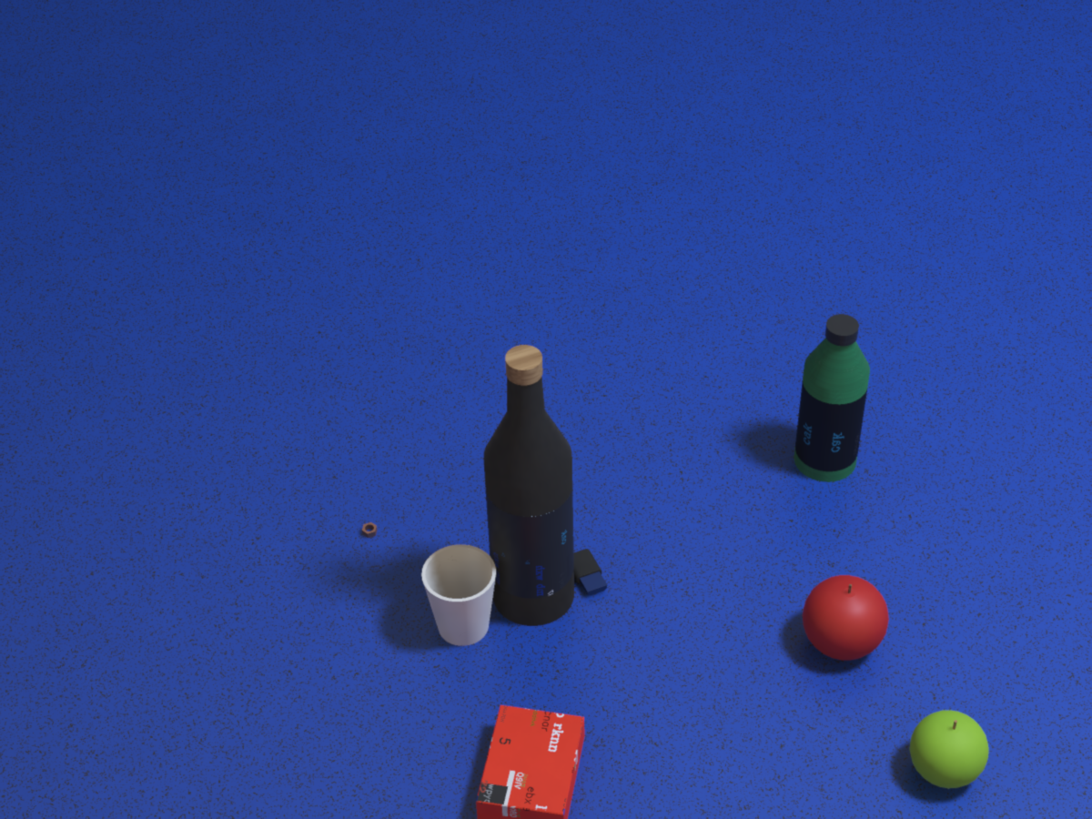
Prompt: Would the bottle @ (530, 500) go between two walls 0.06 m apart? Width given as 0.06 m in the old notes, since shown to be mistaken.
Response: No.

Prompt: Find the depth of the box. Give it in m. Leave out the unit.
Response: 1.48

